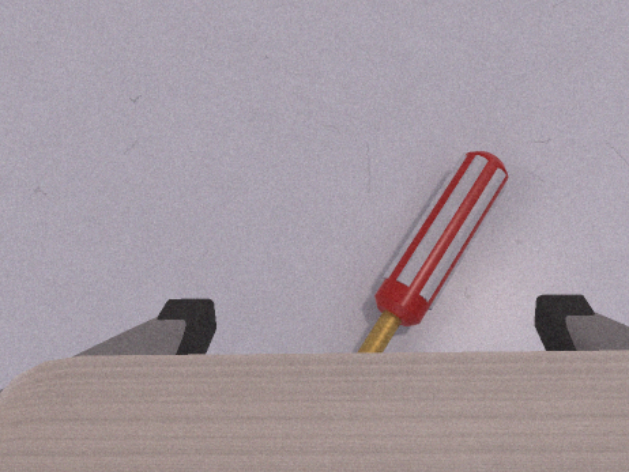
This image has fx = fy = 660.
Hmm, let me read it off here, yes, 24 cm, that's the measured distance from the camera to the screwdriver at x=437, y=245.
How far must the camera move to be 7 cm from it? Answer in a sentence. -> That comes to 17 cm.
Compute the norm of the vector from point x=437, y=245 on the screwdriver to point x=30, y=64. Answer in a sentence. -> I get 18 cm.
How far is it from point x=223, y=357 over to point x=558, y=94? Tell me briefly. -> 25 cm
